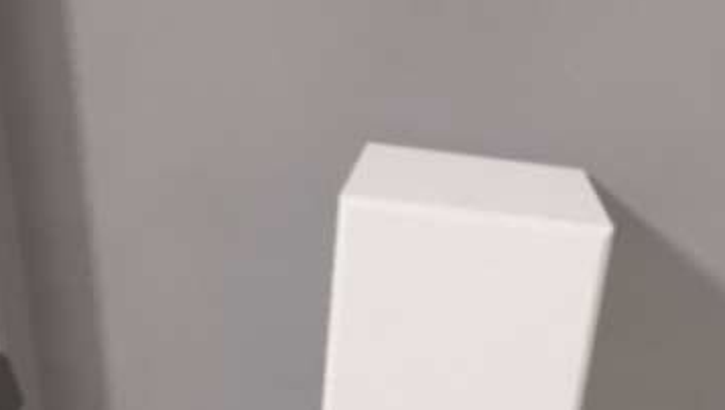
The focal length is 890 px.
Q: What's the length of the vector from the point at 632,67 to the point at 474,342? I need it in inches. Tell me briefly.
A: Approximately 2.1 inches.
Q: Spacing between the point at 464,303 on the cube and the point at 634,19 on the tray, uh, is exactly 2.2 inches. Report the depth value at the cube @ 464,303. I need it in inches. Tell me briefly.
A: The camera is 4.6 inches from the cube @ 464,303.
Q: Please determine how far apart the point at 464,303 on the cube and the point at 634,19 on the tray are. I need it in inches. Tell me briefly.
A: 2.2 inches, going by the figure you gave.
